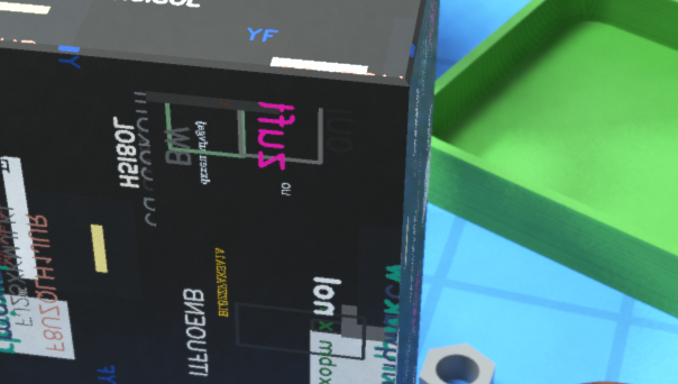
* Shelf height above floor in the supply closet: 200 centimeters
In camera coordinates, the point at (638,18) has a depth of 48.4 centimeters.
